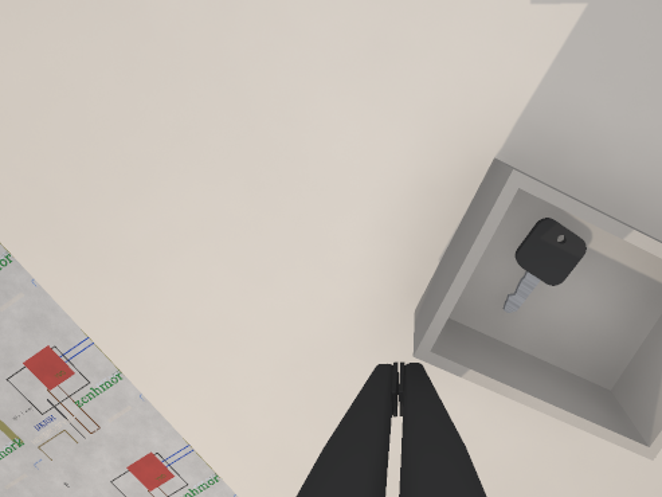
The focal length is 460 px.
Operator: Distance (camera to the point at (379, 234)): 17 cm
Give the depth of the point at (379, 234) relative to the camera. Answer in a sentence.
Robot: You said it's 17 cm.
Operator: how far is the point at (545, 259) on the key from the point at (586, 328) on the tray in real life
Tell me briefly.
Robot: 3.5 cm
